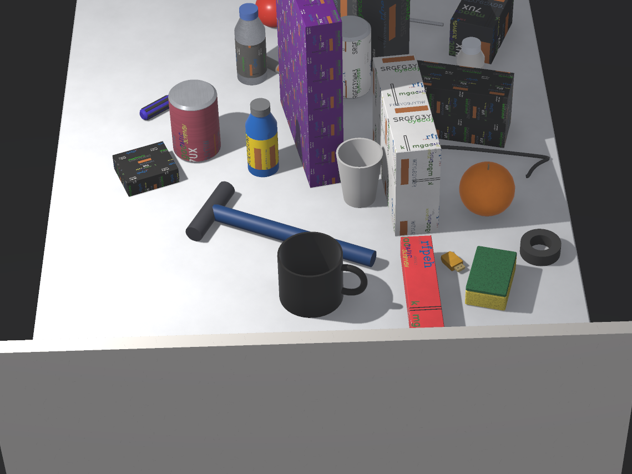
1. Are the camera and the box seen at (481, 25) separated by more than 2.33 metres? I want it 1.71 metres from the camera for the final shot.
yes
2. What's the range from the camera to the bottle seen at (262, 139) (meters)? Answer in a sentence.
The bottle seen at (262, 139) sits about 2.62 metres away.
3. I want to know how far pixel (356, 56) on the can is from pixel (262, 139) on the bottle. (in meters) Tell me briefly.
Estimated: 0.23 metres.
